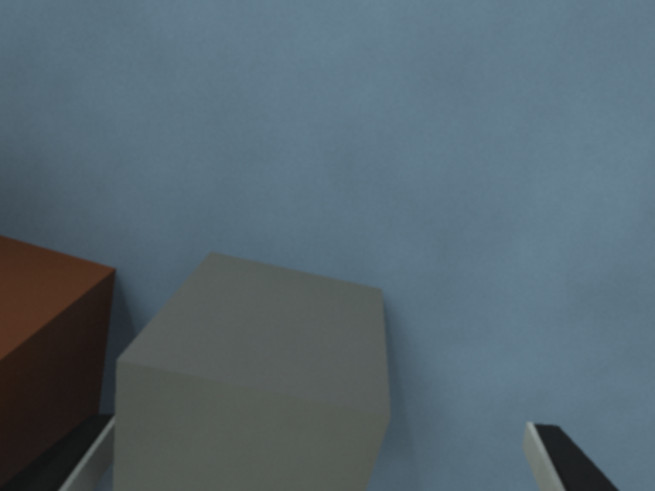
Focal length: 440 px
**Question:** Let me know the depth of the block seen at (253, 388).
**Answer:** approximately 74 mm

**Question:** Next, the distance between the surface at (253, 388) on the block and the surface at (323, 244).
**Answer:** approximately 48 mm

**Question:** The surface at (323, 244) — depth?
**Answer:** approximately 114 mm

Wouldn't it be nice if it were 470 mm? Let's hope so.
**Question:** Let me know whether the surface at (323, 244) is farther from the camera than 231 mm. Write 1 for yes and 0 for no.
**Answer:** 0

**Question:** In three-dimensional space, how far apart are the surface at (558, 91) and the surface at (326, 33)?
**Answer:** approximately 53 mm

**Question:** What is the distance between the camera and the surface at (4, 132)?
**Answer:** approximately 110 mm

